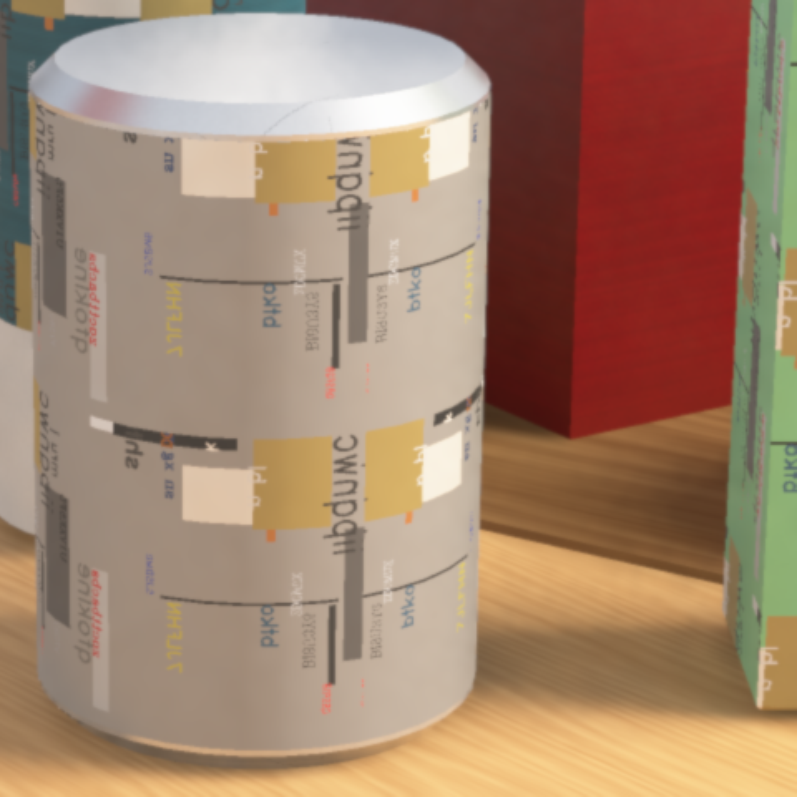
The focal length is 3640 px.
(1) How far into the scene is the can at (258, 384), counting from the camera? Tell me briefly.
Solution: 22.1 in or so.
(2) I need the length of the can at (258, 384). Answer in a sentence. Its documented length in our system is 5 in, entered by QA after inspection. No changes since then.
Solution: The stated value is 5 in.
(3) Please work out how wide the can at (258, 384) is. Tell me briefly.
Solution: 2.9 in wide.
